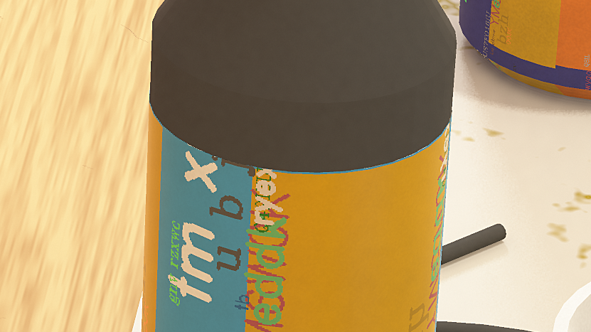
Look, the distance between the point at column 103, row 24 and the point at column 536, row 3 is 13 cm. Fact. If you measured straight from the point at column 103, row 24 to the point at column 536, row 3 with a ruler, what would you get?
13 cm
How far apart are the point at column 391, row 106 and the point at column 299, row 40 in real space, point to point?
2.5 cm
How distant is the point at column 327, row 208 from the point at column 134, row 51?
27.8 cm
